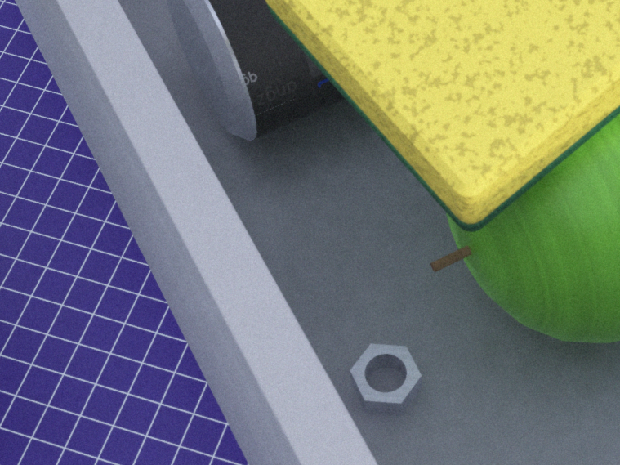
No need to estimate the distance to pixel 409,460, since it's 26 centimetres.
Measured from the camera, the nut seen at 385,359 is 27 centimetres away.
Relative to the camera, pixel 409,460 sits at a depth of 26 centimetres.
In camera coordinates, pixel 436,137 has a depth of 20 centimetres.
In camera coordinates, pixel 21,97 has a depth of 32 centimetres.
